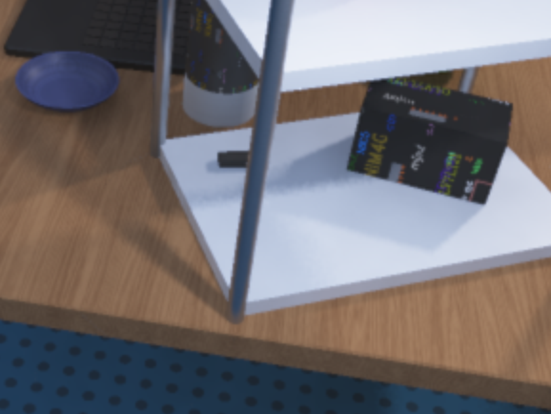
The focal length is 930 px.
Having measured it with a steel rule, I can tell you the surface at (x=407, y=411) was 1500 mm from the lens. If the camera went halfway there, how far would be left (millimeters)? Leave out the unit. 750
